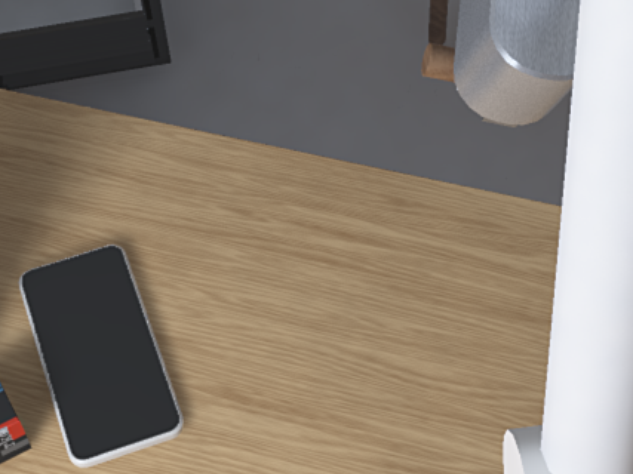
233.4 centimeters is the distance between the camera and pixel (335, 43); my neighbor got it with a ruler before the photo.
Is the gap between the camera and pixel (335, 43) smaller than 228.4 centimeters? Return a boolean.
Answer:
false
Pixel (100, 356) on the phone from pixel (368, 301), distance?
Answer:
18.6 centimeters
